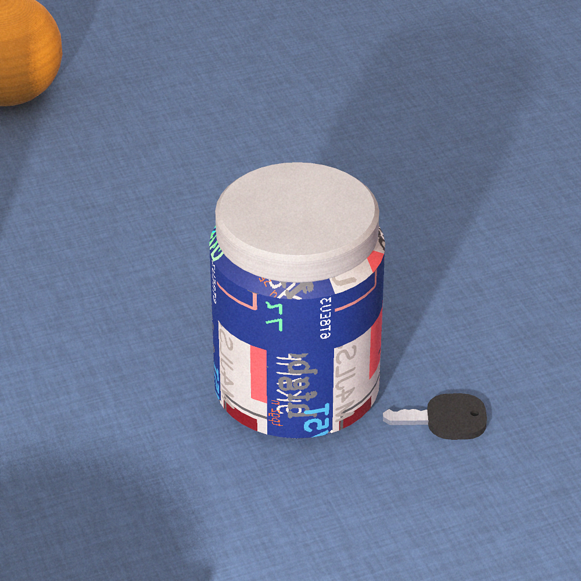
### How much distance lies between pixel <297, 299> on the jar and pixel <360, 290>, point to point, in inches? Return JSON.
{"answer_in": 1.2}

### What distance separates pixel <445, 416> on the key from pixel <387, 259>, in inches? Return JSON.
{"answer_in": 4.9}

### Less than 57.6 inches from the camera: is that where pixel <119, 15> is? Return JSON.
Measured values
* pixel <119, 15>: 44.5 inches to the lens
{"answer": true}

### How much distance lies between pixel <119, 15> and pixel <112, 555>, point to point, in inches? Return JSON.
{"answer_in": 17.7}

